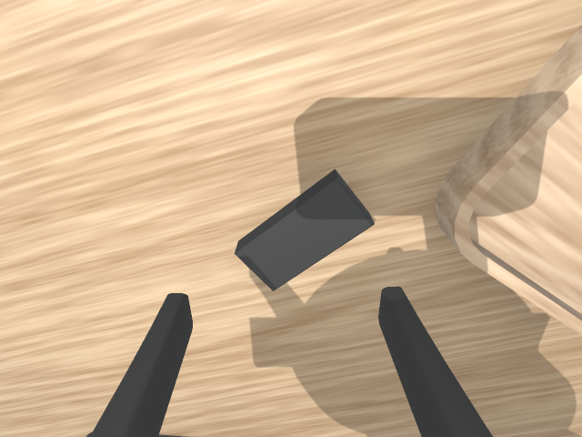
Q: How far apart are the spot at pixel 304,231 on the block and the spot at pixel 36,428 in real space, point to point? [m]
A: approximately 0.221 meters
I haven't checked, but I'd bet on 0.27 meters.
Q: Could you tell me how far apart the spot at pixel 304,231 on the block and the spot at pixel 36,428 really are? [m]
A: approximately 0.221 meters
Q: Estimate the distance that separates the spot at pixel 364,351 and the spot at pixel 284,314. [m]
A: approximately 0.049 meters
